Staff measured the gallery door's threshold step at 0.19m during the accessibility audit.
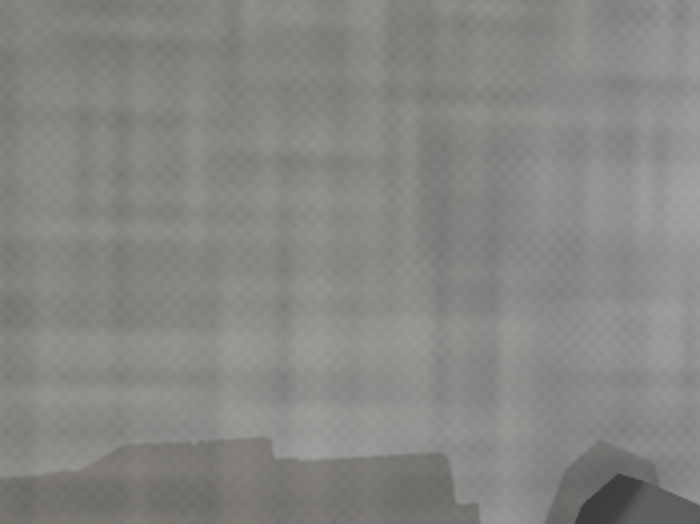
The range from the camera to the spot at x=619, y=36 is 0.164m.
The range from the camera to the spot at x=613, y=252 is 0.162m.
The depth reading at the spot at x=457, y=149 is 0.158m.
